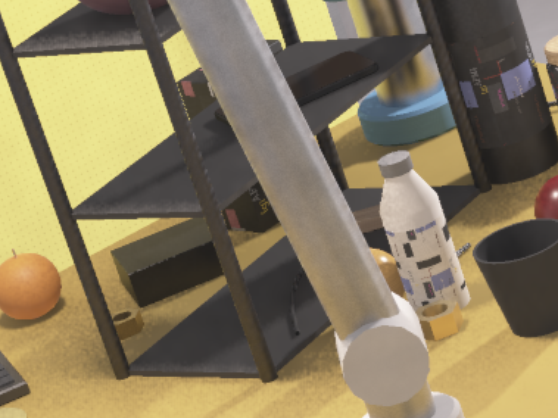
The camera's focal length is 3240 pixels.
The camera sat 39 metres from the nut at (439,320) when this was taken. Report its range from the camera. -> About 2.91 metres, going by the photo. Is 39 metres a typo?
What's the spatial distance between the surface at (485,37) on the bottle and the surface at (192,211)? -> ~0.41 metres
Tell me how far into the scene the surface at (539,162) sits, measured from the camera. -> ~3.2 metres
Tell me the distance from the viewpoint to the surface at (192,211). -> ~2.91 metres
